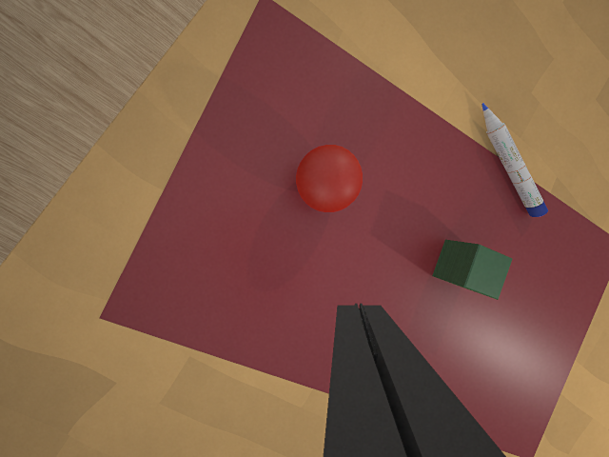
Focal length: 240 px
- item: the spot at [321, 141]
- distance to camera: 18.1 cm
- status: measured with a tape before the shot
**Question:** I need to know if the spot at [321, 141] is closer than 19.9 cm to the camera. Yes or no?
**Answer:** Yes

